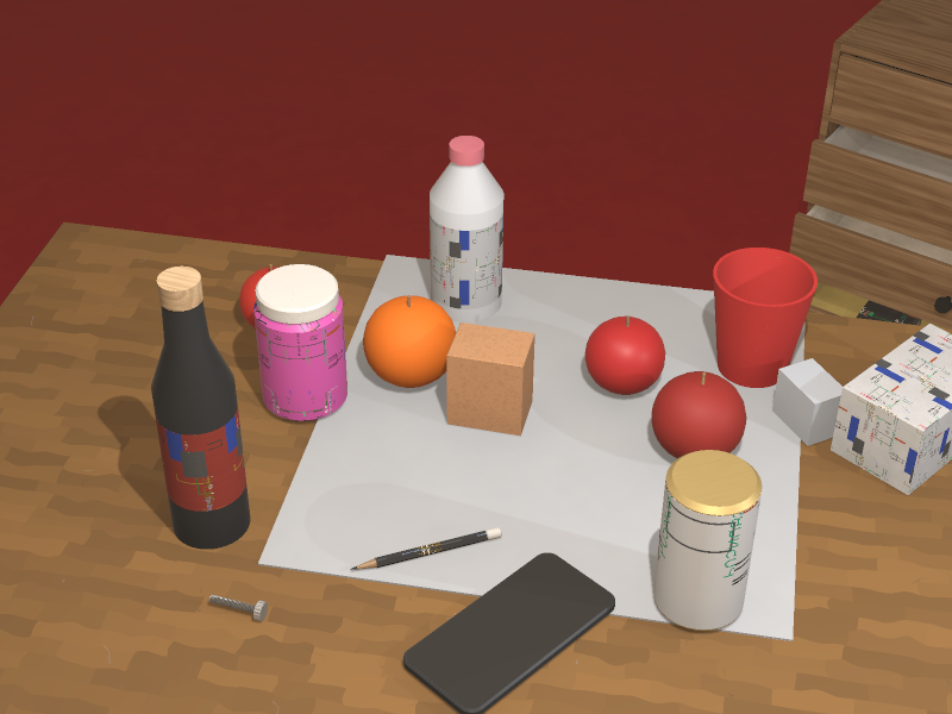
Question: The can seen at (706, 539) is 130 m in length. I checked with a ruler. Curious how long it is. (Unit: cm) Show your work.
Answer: 130 m can't be right, so I'll go by the picture.
Distance ~ 110.8 cm
Endpoints: (697, 630), (717, 450)
Span in the image = sqrt((717 - 697)**2 + (630 - 450)**2) = 181 px
Focal length ~ 1560 px
Physical span = distance * span in the image / focal length = 110.8 * 181 / 1560 = 12.9 cm
